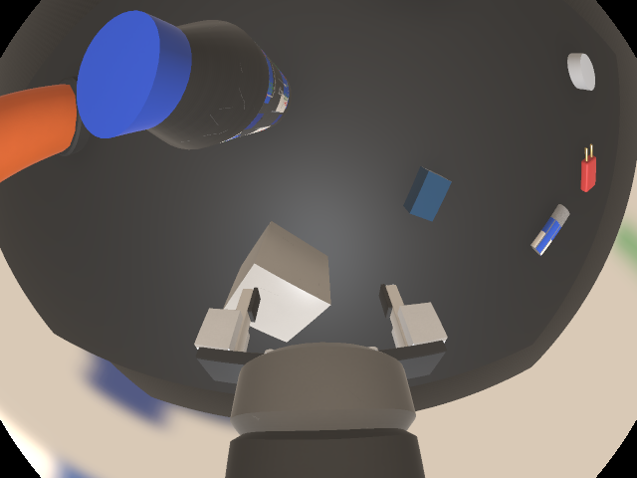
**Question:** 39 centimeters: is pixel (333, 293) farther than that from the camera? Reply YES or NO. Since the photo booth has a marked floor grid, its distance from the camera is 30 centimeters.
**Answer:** NO

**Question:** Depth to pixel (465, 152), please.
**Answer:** 20 centimeters

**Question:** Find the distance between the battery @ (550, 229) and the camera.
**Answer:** 23 centimeters

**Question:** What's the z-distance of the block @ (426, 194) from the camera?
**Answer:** 21 centimeters

